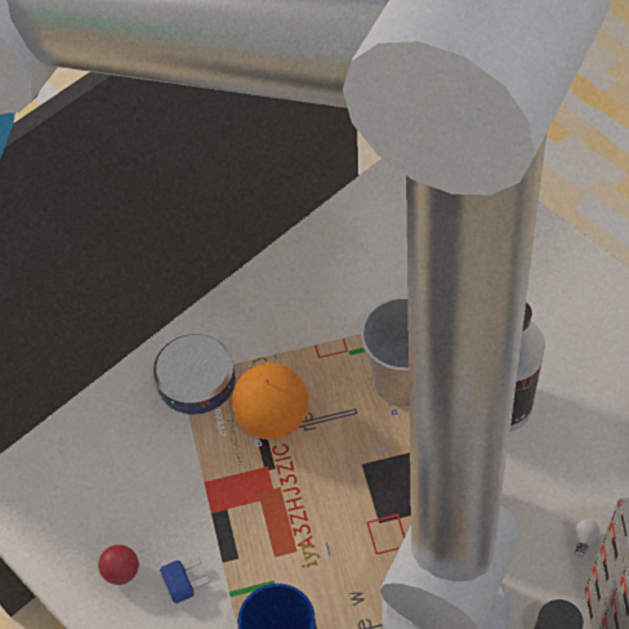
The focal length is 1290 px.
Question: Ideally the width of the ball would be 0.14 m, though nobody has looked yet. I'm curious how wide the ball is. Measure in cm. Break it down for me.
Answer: Depth ≈ 125.3 cm
Endpoints: (104, 579), (132, 550)
Size in pixels = √((132 − 104)² + (579 − 550)²) = 40 px
Actual size = depth × size in pixels / focal length = 125.3 × 40 / 1290 = 3.9 cm
